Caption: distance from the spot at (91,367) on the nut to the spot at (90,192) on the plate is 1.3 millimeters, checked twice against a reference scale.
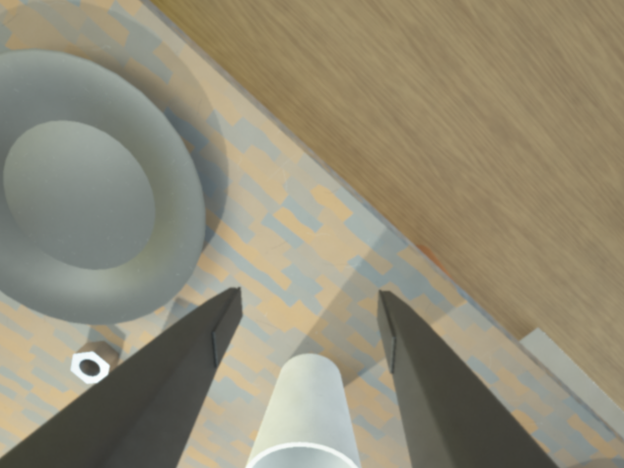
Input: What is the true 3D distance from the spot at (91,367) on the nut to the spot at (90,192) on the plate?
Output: That 1.3 millimeters doesn't fit this picture. I'd estimate 169 millimeters.
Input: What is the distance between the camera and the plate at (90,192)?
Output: Around 272 millimeters.
